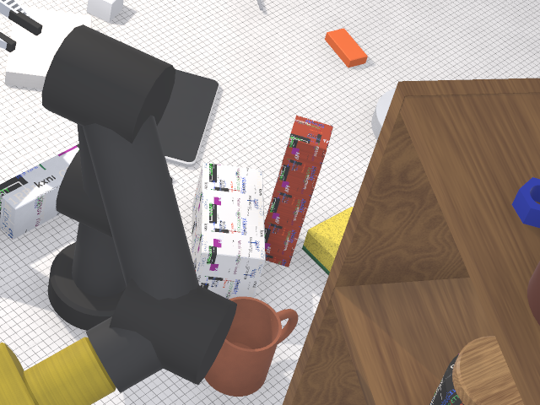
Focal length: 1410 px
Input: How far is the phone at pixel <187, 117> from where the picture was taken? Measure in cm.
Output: Approximately 170.8cm.
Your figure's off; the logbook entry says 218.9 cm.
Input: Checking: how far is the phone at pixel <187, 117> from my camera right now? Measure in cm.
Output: 218.9cm.
